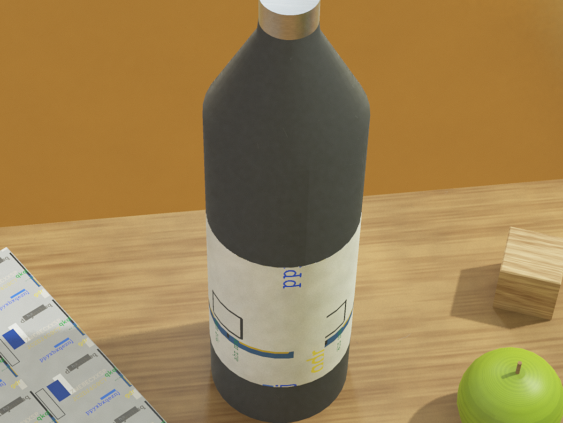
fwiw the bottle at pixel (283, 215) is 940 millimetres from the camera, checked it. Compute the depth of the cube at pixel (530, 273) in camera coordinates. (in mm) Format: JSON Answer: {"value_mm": 1164}
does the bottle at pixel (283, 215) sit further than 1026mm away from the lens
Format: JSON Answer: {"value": false}
